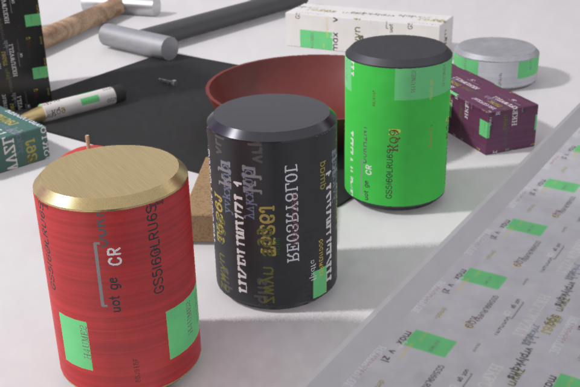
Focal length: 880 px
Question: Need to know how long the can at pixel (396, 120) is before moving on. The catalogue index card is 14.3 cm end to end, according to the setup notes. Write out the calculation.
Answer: Depth ≈ 62.4 cm
Endpoints: (397, 210), (398, 34)
Size in the image = √((398 − 397)² + (210 − 34)²) = 176 px
Actual size = depth × size in the image / focal length = 62.4 × 176 / 880 = 12.5 cm
